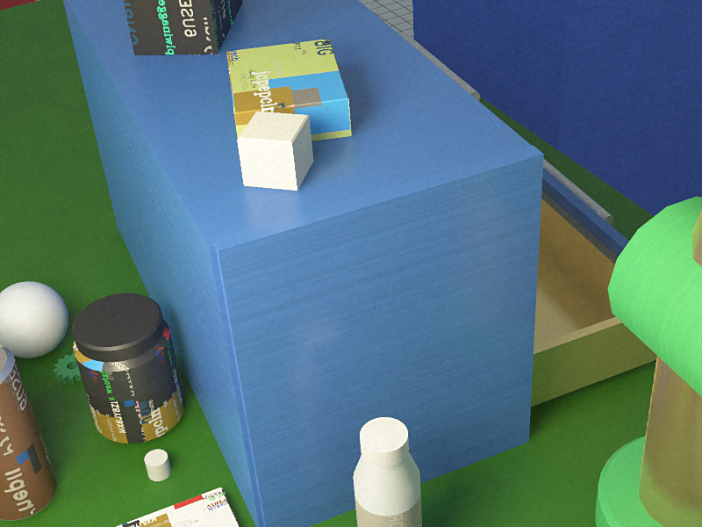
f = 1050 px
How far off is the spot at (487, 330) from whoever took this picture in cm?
72 cm
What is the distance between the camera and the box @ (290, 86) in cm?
68.9 cm
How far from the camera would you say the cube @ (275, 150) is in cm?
62.4 cm
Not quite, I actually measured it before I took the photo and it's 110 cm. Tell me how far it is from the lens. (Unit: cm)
110 cm
